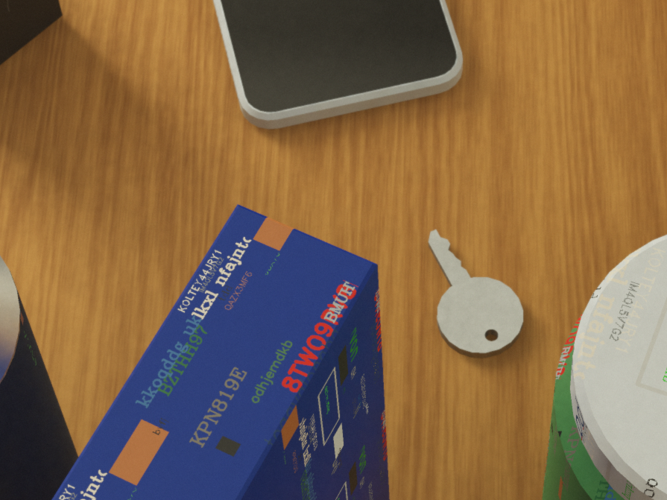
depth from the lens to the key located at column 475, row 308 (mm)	610
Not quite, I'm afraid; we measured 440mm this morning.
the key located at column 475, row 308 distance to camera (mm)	440
